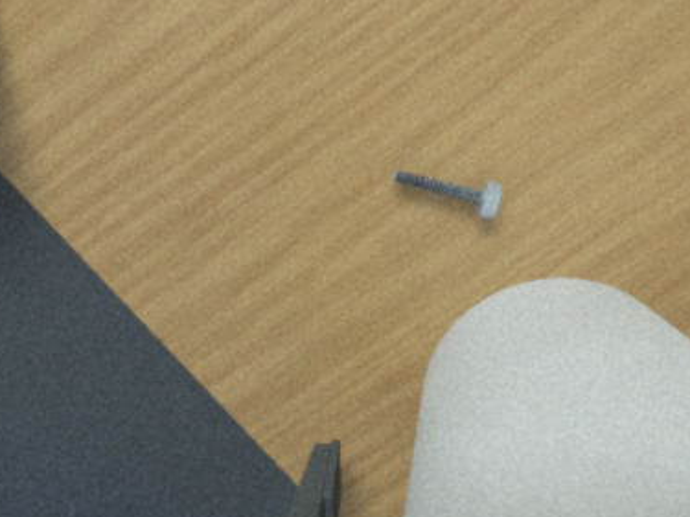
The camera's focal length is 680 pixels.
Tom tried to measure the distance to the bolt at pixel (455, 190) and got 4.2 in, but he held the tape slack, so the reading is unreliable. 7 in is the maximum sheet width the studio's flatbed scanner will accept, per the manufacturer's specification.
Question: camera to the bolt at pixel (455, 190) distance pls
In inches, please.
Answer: 5.2 in

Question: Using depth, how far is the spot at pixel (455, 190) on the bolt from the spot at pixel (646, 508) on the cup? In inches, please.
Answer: 3 in

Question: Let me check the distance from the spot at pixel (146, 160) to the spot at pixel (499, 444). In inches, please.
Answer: 3.5 in

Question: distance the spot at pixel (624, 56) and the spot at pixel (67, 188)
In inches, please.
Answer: 4.5 in

